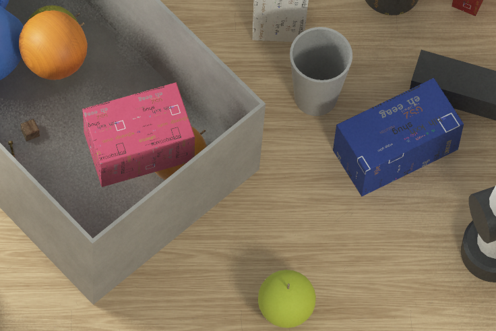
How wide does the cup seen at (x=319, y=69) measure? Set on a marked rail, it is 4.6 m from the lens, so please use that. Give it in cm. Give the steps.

Distance from the camera = 460.0 cm (from the question)
Endpoints: (292, 71), (348, 71)
Apparent size = 348 − 292 = 56 px
Focal length ≈ 3100 px
Real size = distance from the camera × apparent size ÷ focal length = 460.0 × 56 ÷ 3100 = 8.3 cm
